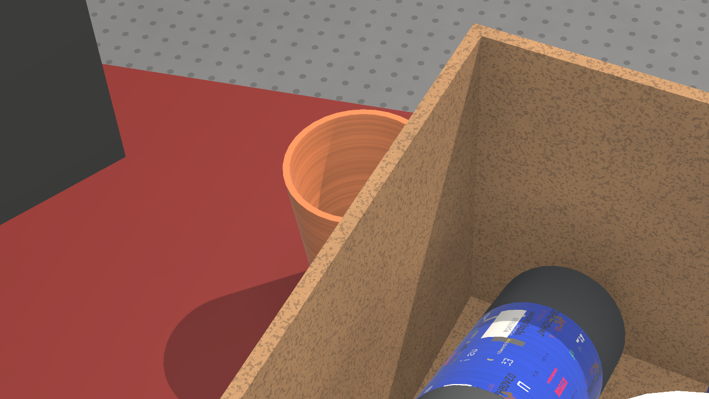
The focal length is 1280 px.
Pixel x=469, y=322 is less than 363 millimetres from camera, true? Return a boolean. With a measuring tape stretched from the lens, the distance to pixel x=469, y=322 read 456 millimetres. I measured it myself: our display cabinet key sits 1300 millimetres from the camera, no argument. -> False
